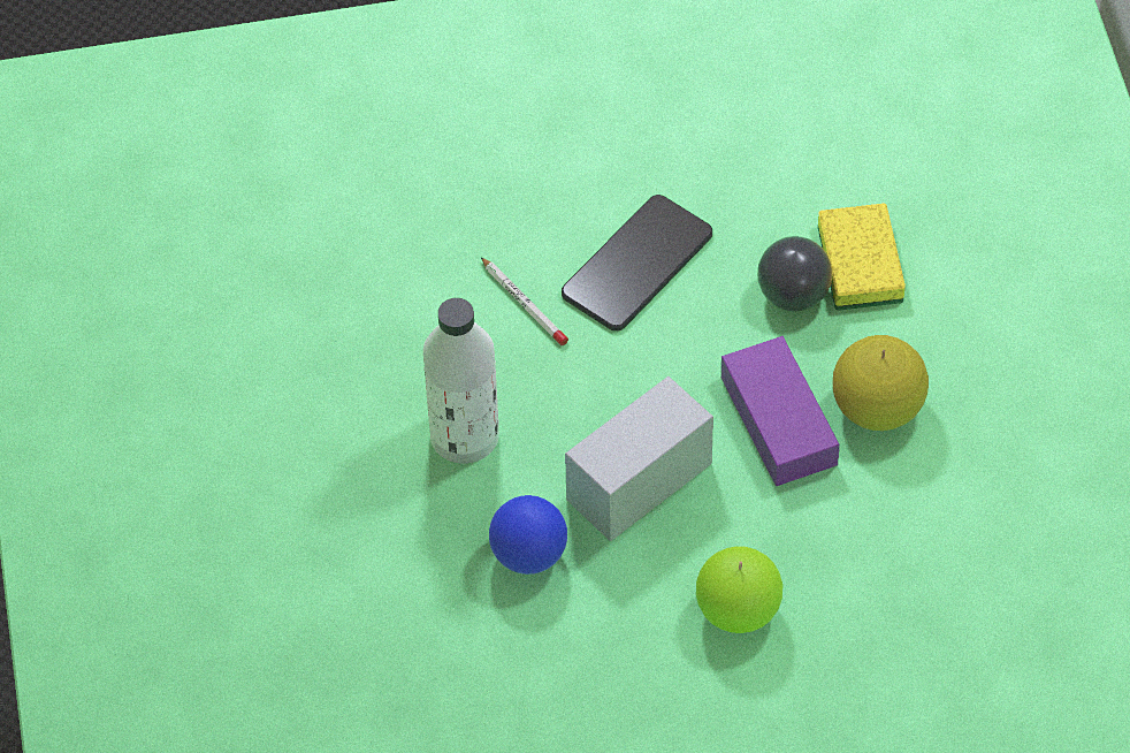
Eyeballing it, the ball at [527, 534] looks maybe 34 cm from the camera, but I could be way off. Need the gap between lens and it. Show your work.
True span ~ 6.5 cm
Edge pixels: (489, 534), (566, 534)
Span in the image = 566 - 489 = 77 px
Focal length ~ 3490 px
Distance from the camera = focal length * true span / span in the image = 3490 * 6.5 / 77 = 294.6 cm
